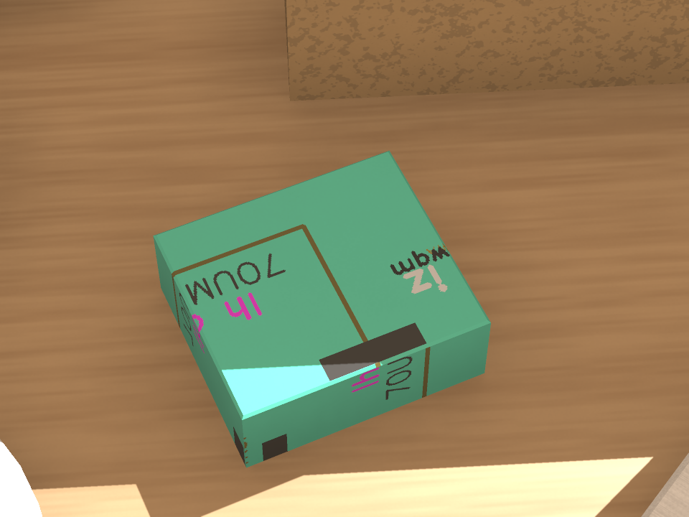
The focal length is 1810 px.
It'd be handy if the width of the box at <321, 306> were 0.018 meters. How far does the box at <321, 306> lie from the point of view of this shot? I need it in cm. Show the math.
True size: about 8.1 cm
Opposite edges: (192, 354), (448, 252)
Apparent size = sqrt((448 - 192)^2 + (354 - 252)^2) = 276 px
Depth = focal length * true size / apparent size = 1810 * 8.1 / 276 = 53.1 cm
